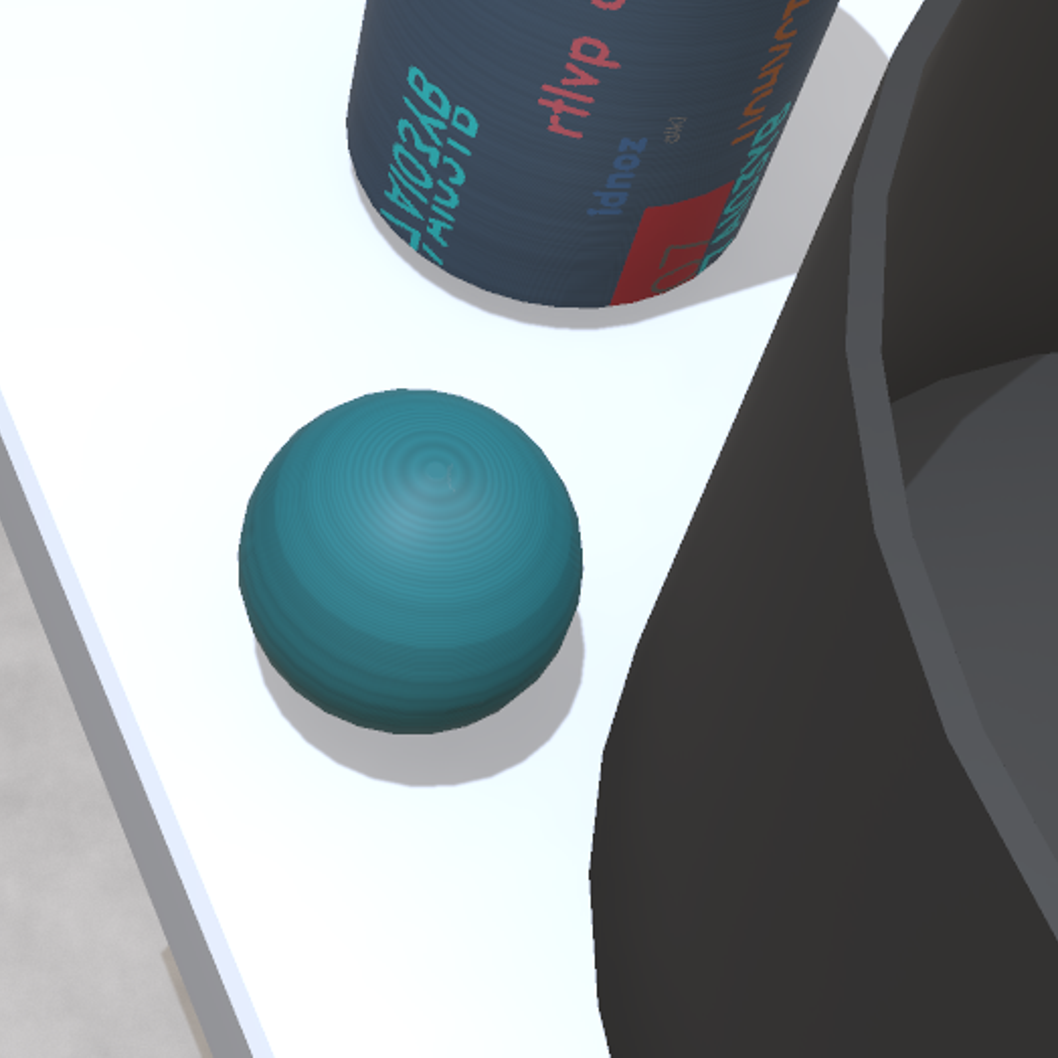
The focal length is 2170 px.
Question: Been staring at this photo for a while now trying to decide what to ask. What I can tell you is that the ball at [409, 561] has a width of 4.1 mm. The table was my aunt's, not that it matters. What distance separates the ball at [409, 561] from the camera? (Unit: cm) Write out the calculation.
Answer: 4.1 mm can't be right, so I'll go by the picture.
Real size ≈ 4.1 cm
Edge pixels: (239, 561), (581, 561)
Apparent size = 581 - 239 = 342 px
Depth = focal length * real size / apparent size = 2170 * 4.1 / 342 = 26.0 cm
